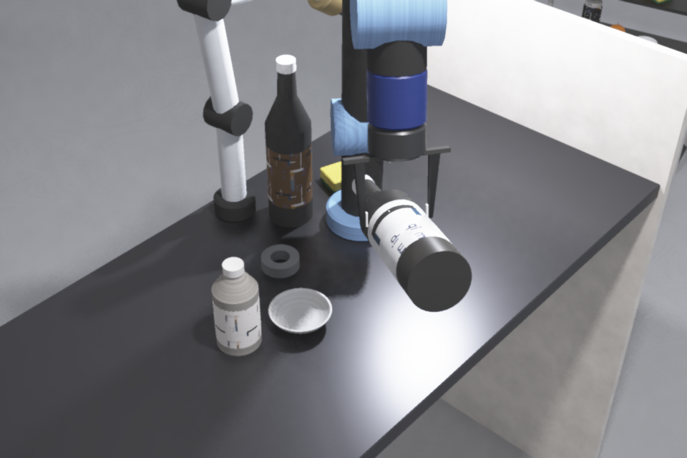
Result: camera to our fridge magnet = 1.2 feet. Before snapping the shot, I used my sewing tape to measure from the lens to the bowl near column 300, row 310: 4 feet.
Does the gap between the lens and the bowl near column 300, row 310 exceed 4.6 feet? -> no
